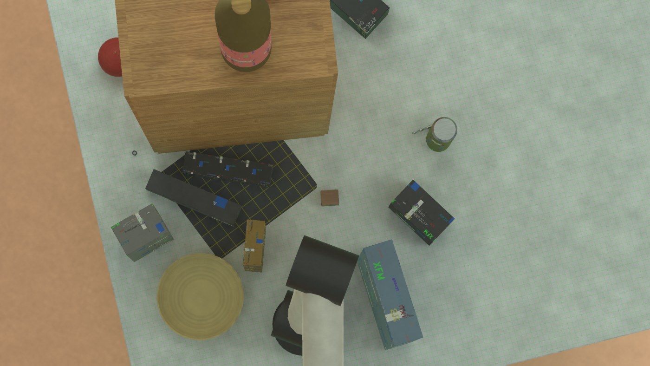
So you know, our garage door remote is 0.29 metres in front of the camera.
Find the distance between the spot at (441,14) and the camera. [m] 3.37
